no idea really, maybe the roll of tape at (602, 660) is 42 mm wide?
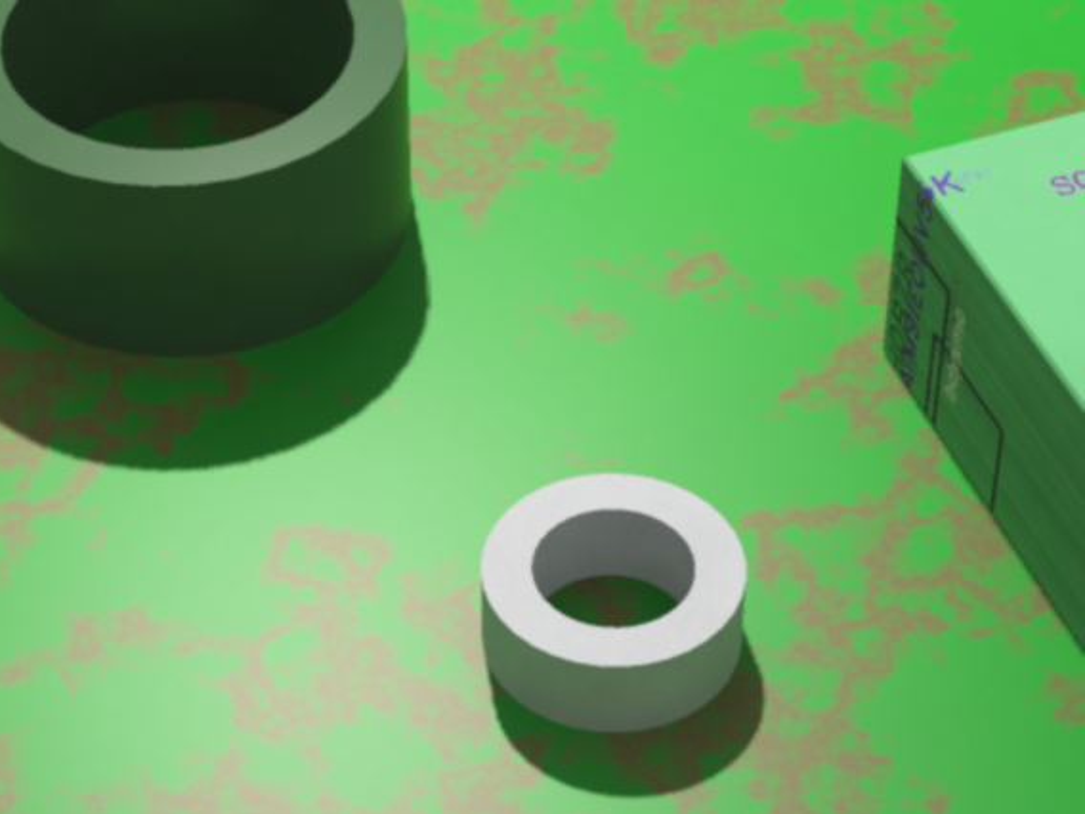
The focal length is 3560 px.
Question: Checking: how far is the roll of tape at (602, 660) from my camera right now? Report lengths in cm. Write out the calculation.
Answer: Physical size ≈ 5.0 cm
Edges: (482, 602), (744, 602)
Size in the image = 744 − 482 = 262 px
Depth = focal length × physical size / size in the image = 3560 × 5.0 / 262 = 67.9 cm
